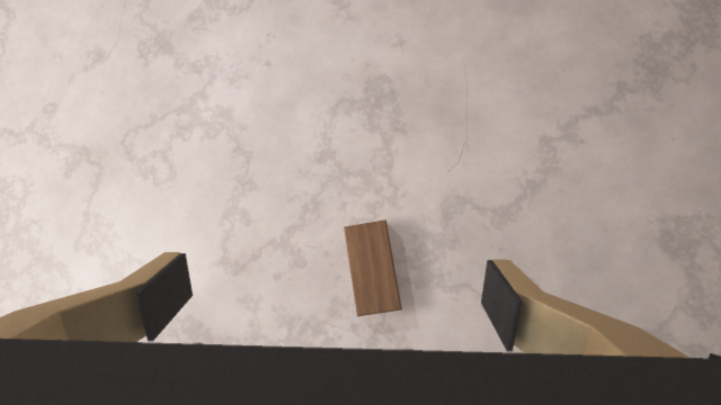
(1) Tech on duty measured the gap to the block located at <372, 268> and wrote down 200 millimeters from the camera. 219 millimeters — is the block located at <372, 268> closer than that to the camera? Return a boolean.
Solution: true
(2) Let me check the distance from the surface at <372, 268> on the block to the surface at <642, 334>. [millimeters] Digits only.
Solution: 151
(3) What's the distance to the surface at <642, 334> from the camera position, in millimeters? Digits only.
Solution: 56
